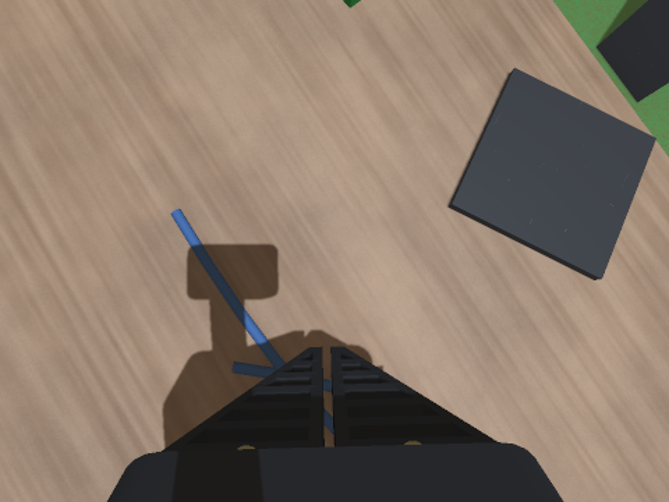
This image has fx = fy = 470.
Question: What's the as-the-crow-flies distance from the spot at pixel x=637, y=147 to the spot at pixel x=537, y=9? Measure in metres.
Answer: About 0.091 metres.

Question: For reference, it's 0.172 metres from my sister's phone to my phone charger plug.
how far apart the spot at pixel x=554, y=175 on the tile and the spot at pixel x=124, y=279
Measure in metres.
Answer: About 0.215 metres.

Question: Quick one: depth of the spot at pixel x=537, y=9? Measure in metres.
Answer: About 0.262 metres.

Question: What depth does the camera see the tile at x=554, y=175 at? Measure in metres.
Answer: About 0.241 metres.

